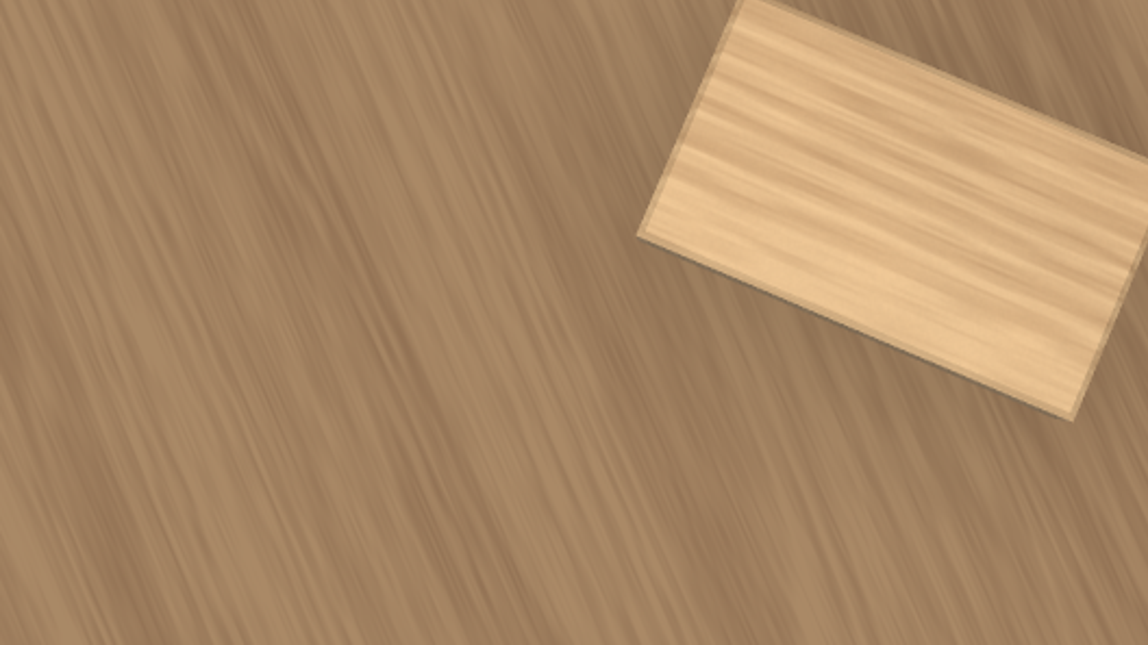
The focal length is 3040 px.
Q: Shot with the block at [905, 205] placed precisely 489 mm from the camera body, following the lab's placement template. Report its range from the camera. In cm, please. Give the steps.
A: Depth: about 48.9 cm (as stated)
No estimate is needed, so the answer is 48.9 cm.
